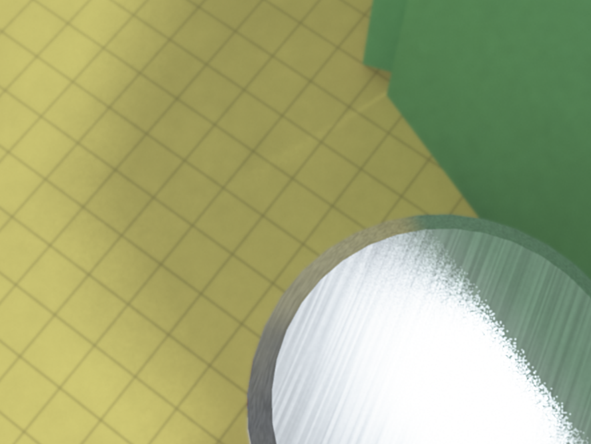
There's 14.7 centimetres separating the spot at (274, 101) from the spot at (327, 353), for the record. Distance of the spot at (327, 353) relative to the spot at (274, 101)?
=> 14.7 centimetres.
